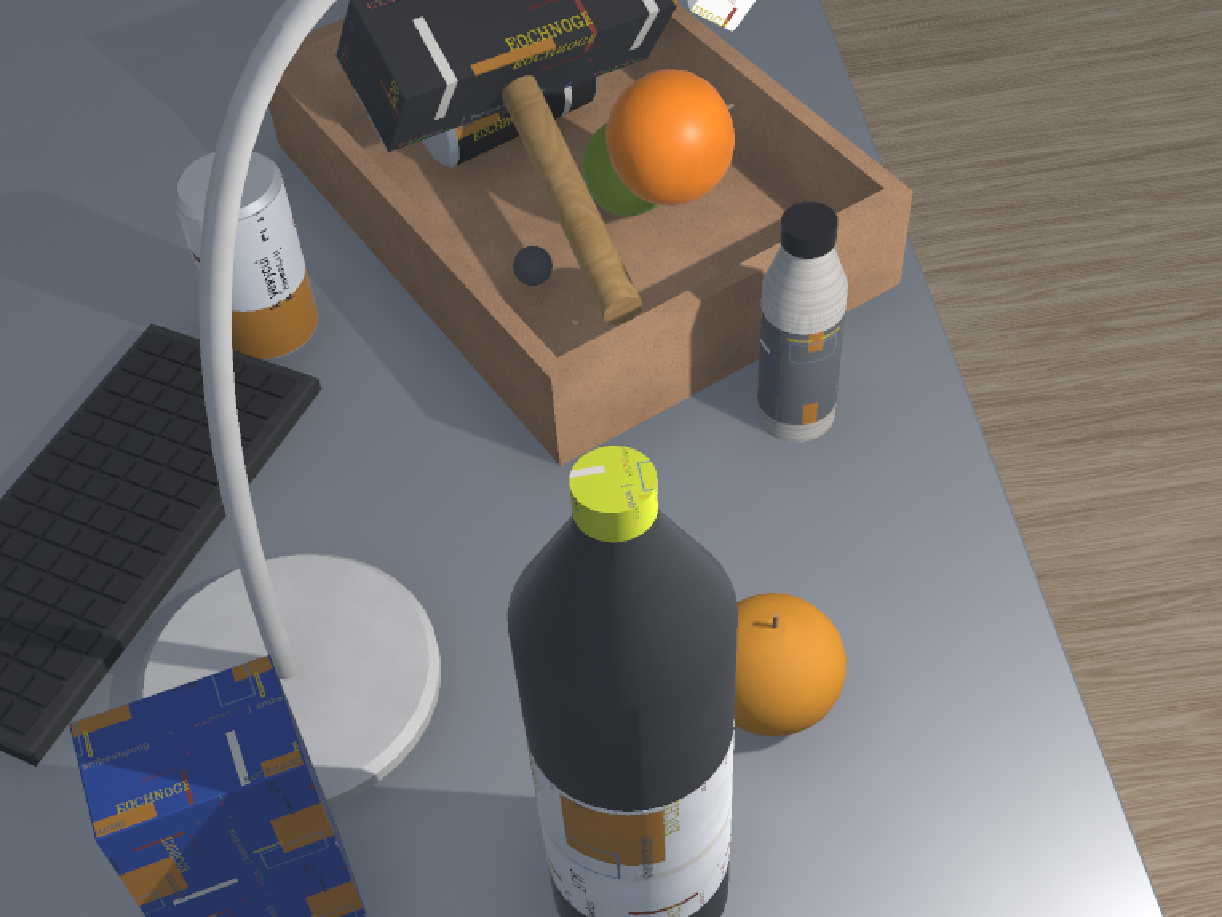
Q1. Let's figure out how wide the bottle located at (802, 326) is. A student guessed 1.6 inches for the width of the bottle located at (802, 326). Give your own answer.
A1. approximately 1.8 inches

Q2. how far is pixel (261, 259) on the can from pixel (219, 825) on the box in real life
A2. approximately 16.6 inches

